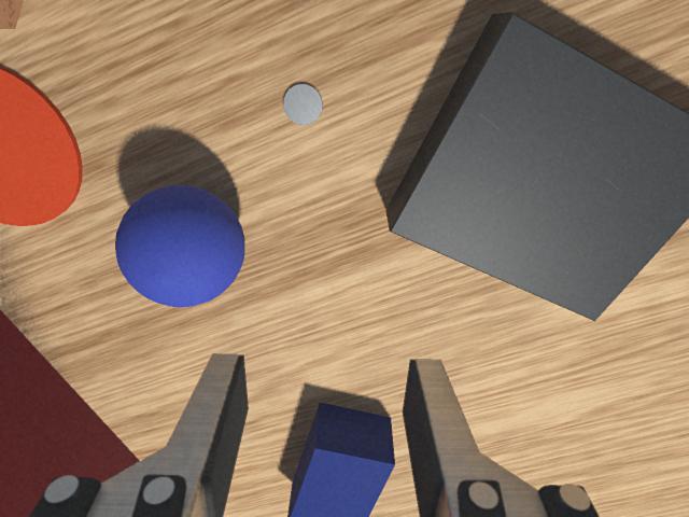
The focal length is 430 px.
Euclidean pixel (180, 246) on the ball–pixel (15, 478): 62.8 cm.
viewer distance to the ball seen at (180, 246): 20.8 cm.
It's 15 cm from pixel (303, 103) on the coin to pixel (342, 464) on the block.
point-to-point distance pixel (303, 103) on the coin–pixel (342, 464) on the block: 15 cm.
